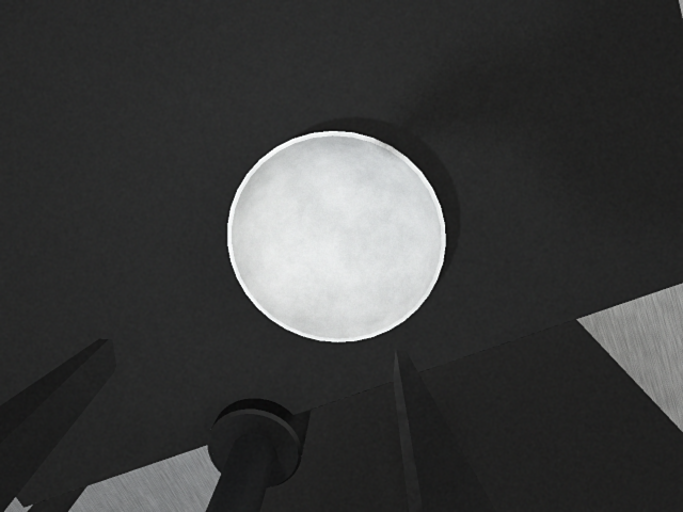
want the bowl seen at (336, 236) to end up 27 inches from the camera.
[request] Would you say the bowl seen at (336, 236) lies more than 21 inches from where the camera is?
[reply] No.
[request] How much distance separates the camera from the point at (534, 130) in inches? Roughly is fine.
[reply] The point at (534, 130) has a depth from the camera of 14 inches.
